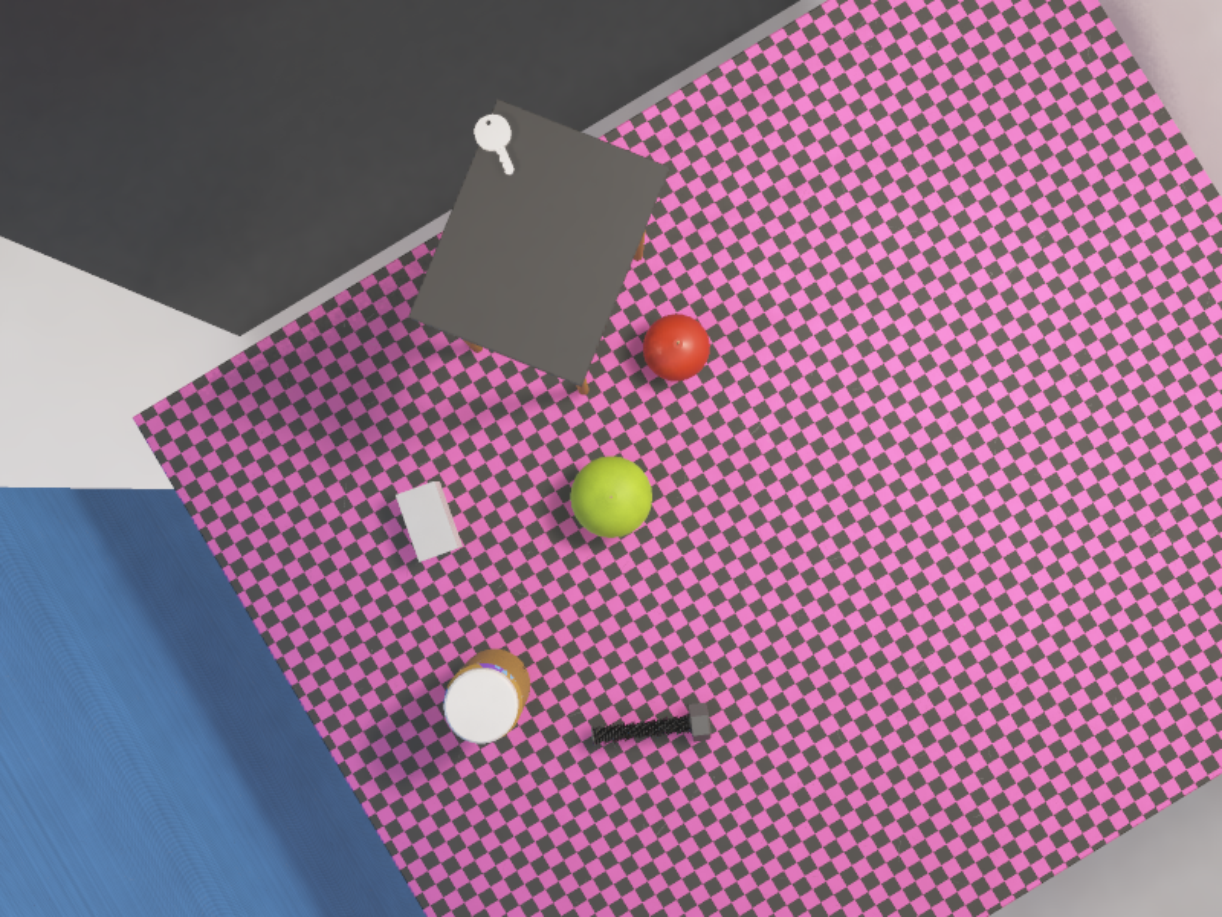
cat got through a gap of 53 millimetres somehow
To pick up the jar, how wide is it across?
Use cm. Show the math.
Depth ≈ 100.3 cm
Endpoints: (461, 670), (515, 724)
Size in the image = √((515 − 461)² + (724 − 670)²) = 76 px
Focal length ≈ 1150 px
True size = depth × size in the image / focal length = 100.3 × 76 / 1150 = 6.6 cm
